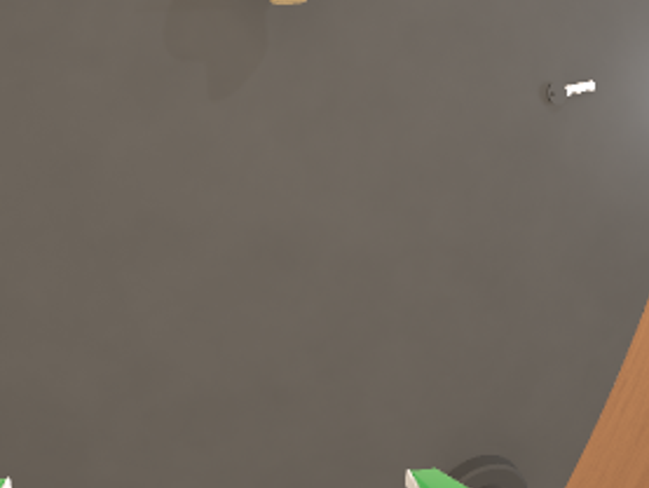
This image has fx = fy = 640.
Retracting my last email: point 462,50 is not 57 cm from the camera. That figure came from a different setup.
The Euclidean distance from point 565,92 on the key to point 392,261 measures 19.9 cm.
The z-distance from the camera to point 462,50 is 46.7 cm.
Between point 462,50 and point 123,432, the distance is 39.8 cm.
